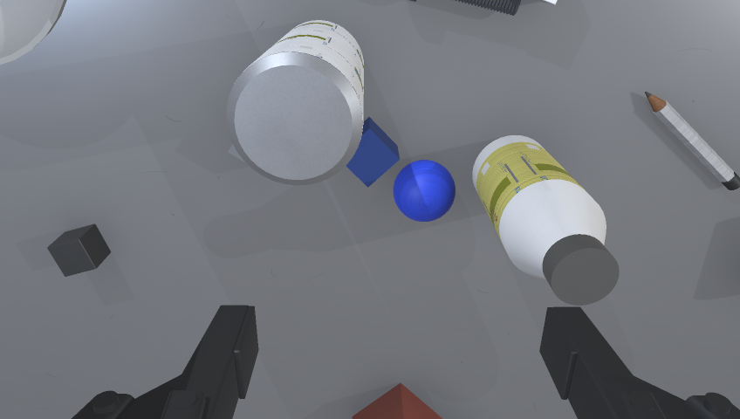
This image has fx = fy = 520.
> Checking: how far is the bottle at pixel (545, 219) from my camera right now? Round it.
approximately 25 centimeters
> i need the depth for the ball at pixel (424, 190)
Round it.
approximately 32 centimeters
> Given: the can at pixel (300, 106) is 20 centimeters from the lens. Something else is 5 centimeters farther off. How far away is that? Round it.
25 centimeters
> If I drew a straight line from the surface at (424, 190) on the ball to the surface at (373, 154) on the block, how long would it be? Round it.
approximately 4 centimeters
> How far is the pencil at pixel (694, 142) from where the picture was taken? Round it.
approximately 34 centimeters
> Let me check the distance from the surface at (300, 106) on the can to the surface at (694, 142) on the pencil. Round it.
approximately 27 centimeters
